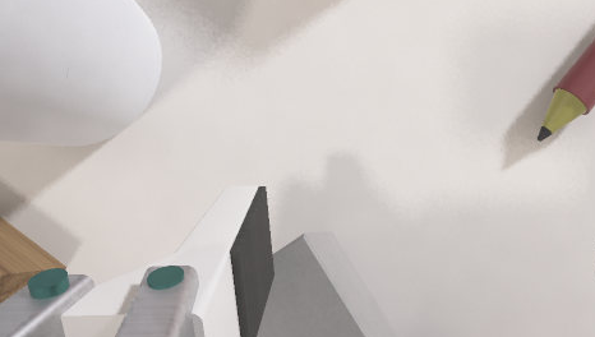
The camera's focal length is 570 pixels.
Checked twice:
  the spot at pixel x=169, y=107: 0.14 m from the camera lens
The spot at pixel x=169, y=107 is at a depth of 0.14 m.
